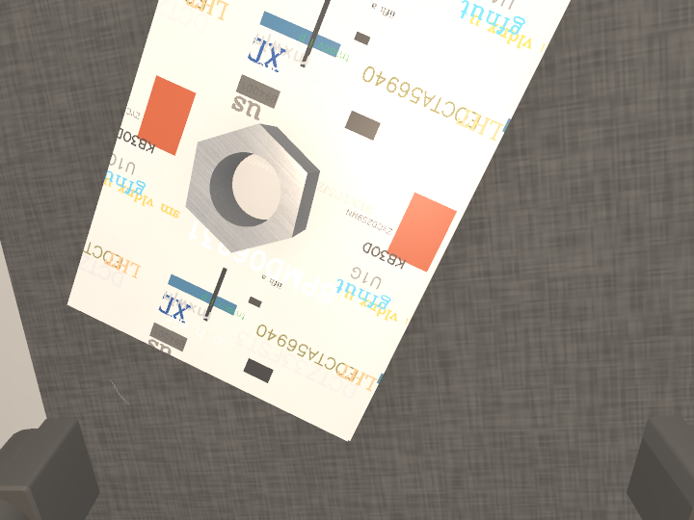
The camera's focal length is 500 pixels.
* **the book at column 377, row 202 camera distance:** 18.2 cm
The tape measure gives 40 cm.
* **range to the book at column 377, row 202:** 40 cm
